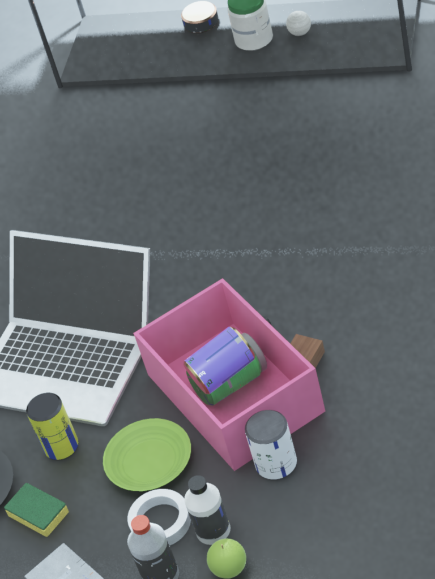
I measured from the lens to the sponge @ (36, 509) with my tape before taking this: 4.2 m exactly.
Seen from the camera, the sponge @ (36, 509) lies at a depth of 4.2 m.
